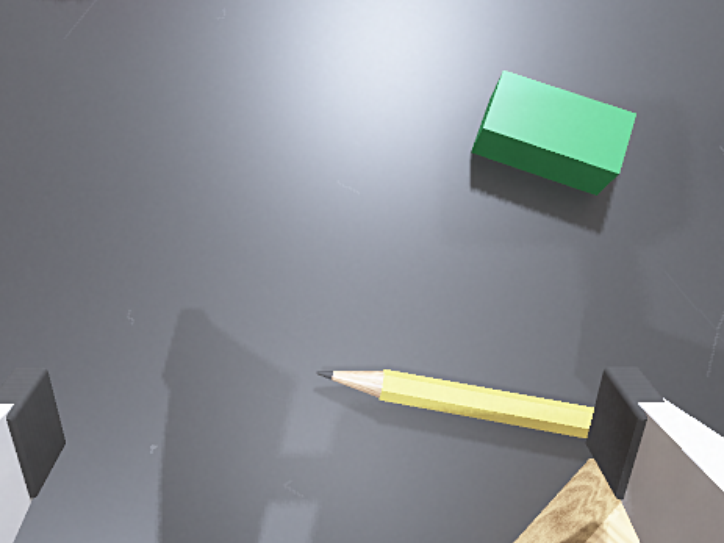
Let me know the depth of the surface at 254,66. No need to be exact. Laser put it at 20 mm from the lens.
I think there's been a mix-up: it looks like 20 centimetres, not 20 mm.
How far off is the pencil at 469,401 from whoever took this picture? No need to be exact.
16 centimetres
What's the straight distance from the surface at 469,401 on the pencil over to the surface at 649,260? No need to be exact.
7 centimetres
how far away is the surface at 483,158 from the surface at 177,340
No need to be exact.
10 centimetres
